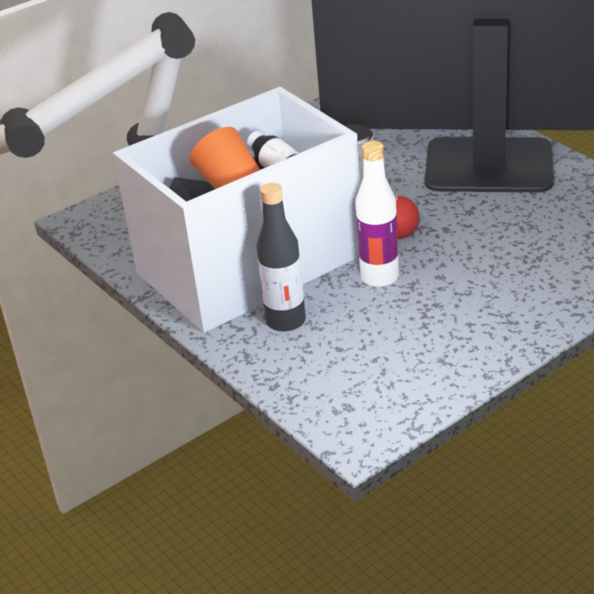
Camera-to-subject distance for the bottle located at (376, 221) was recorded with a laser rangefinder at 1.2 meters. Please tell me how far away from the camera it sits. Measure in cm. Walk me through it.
Depth ≈ 120.0 cm, as given
Answer: 120.0 cm
